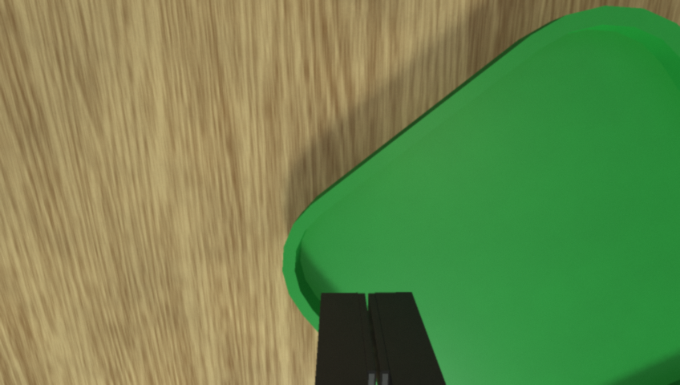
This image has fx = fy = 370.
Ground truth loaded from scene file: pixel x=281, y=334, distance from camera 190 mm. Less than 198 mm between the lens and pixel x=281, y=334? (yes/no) Yes
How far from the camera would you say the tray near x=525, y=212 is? 153 mm from the camera.
